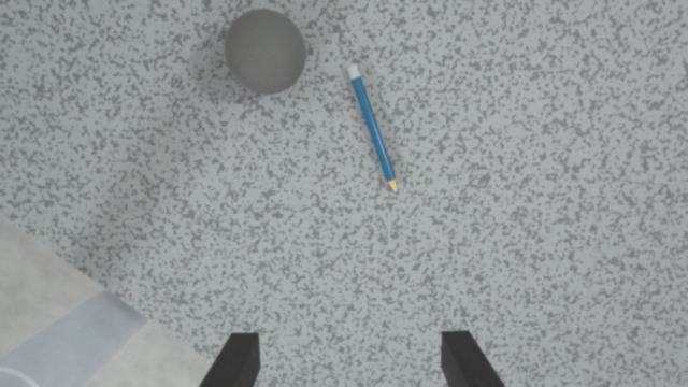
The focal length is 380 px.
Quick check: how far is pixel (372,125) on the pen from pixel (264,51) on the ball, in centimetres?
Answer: That's roughly 11.6 centimeters.
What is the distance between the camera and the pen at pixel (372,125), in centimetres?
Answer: That's 34.9 centimeters.
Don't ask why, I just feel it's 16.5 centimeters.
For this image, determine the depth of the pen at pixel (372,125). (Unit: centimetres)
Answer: Approximately 34.9 centimeters.
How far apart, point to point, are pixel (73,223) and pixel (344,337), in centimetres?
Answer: It's about 29.7 centimeters.
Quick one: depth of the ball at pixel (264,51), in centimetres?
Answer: About 28.4 centimeters from the camera.
